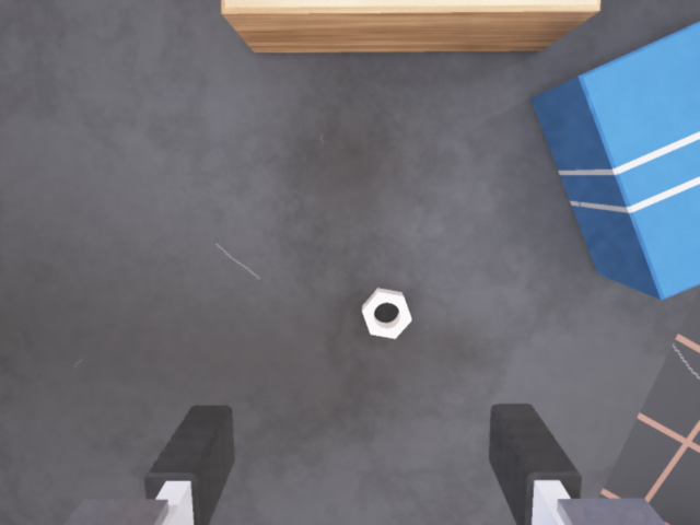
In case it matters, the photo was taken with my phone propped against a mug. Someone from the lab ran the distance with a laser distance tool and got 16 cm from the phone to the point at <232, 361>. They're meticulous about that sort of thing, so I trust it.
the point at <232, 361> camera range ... 16 cm
